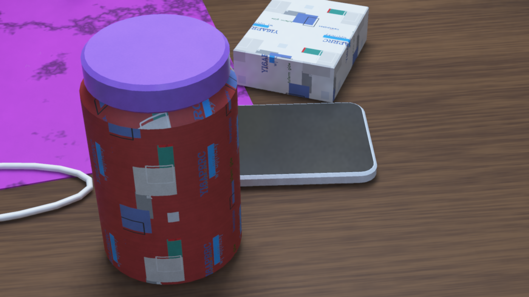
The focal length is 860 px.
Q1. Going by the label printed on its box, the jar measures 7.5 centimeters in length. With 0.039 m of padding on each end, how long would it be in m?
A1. 0.153 m.

